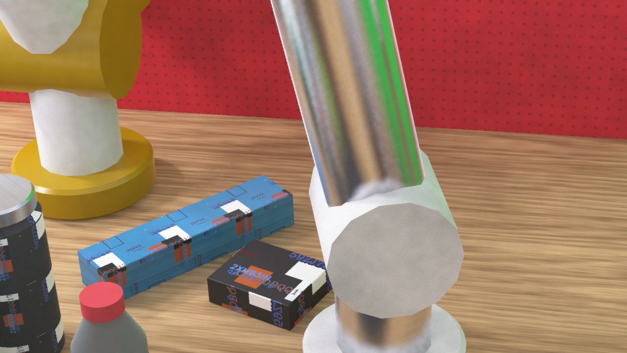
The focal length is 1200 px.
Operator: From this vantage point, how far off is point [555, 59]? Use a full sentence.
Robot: The distance from the camera to point [555, 59] is 1232 mm.
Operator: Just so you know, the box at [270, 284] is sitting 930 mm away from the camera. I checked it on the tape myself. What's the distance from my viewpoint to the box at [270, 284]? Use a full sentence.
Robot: The box at [270, 284] is at a depth of 930 mm.
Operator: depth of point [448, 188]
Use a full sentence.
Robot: Point [448, 188] is at a depth of 1090 mm.
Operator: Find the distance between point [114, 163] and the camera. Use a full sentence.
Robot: The camera sees point [114, 163] at a depth of 1086 mm.
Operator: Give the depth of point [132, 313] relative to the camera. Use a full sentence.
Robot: The distance between the lens and point [132, 313] is 945 mm.
